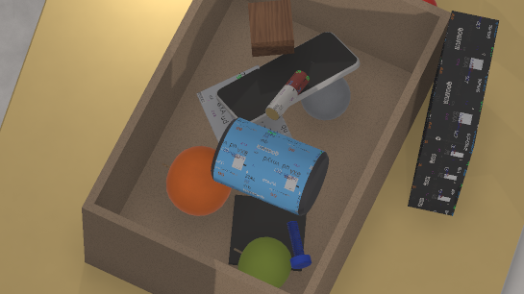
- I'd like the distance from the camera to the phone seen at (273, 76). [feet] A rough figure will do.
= 10
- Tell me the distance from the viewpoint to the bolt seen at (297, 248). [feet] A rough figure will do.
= 9
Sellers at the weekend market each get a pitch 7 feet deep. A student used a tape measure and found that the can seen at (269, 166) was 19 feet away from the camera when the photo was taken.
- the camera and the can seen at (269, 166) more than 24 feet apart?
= Nope
